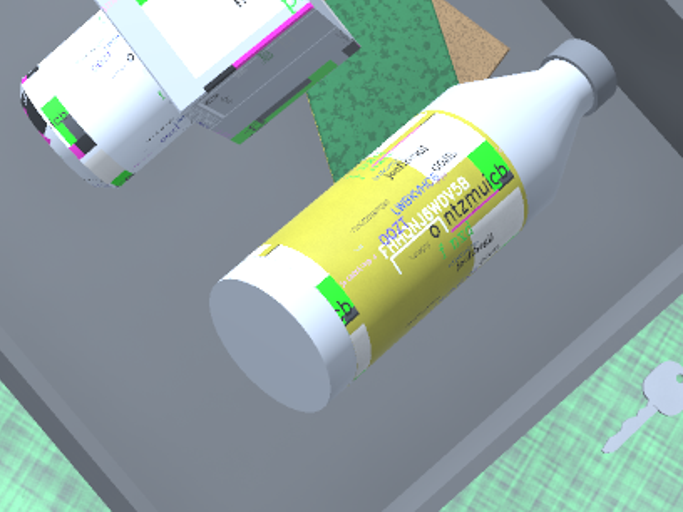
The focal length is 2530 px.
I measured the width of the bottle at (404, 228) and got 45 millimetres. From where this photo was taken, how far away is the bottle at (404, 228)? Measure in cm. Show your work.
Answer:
True span ≈ 4.5 cm (your figure)
Edge pixels: (371, 154), (474, 270)
Apparent span = √((474 - 371)² + (270 - 154)²) = 155 px
Distance = focal length × true span / apparent span = 2530 × 4.5 / 155 = 73.5 cm
